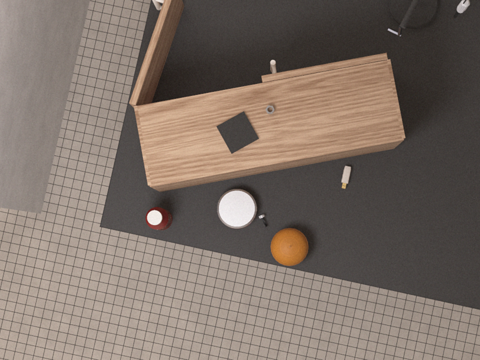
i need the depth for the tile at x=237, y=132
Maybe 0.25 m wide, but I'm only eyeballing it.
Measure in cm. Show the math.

Physical size ≈ 6.2 cm
Edges: (224, 139), (251, 124)
Size in pixels = sqrt((251 - 224)^2 + (139 - 124)^2) = 31 px
Focal length ≈ 1170 px
Depth = focal length * physical size / size in pixels = 1170 * 6.2 / 31 = 234.0 cm
